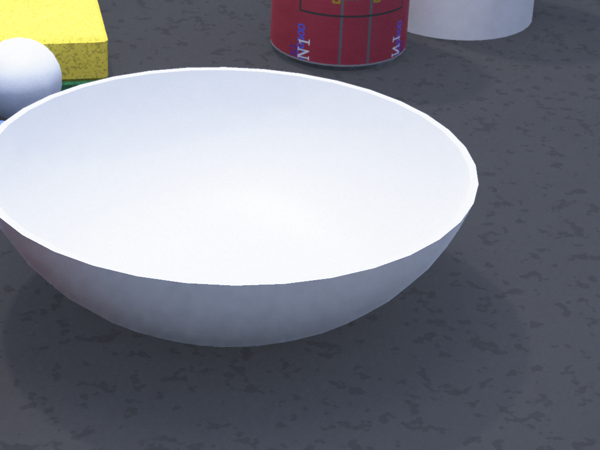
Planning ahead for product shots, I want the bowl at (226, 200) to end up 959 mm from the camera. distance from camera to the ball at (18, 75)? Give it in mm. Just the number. 773
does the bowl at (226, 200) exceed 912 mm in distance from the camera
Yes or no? no
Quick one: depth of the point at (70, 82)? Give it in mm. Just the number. 828
